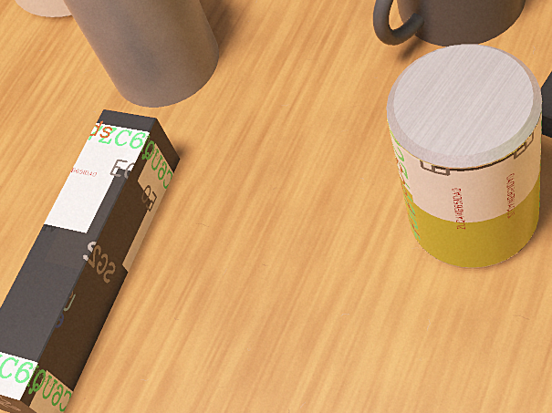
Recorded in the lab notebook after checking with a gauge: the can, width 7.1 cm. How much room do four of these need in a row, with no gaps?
28.4 cm
